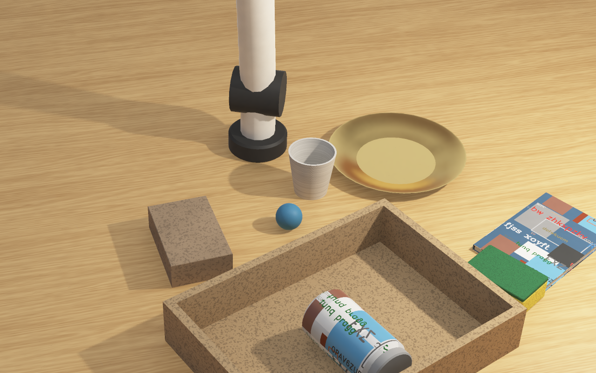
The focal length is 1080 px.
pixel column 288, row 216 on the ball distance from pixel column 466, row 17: 82 centimetres
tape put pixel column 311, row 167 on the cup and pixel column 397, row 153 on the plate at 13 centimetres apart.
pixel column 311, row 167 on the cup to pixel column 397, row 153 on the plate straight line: 13 centimetres
